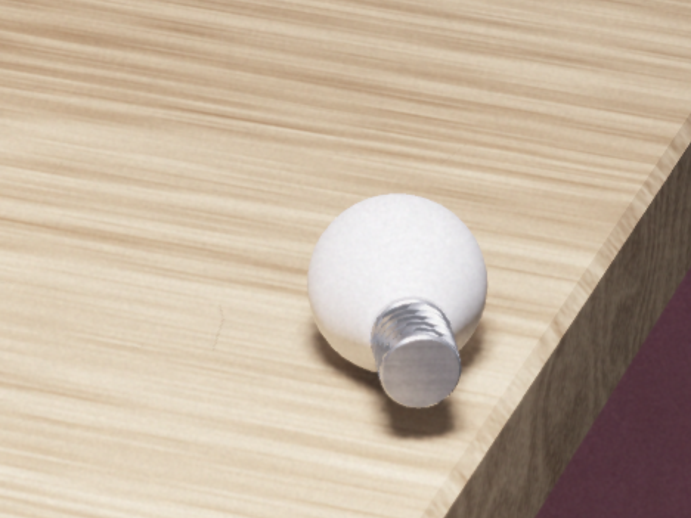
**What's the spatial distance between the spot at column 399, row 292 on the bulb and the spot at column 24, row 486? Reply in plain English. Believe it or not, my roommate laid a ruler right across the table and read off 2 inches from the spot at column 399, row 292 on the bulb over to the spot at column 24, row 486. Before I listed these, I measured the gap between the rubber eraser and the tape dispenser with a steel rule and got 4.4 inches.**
Straight-line distance, the spot at column 399, row 292 on the bulb to the spot at column 24, row 486: 2 inches.

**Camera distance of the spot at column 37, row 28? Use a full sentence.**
The distance between the lens and the spot at column 37, row 28 is 25.4 inches.

